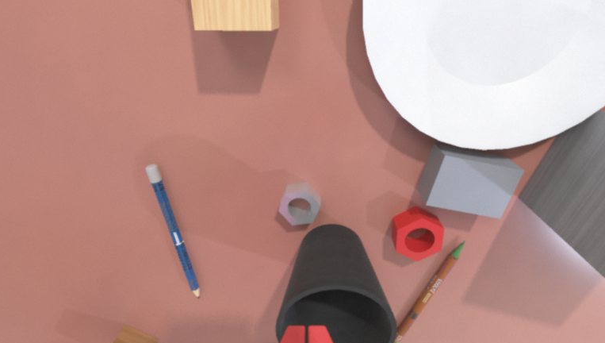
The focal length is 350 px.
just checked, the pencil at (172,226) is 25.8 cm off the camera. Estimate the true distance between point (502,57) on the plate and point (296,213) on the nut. 16.2 cm
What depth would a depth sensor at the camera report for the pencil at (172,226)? 25.8 cm
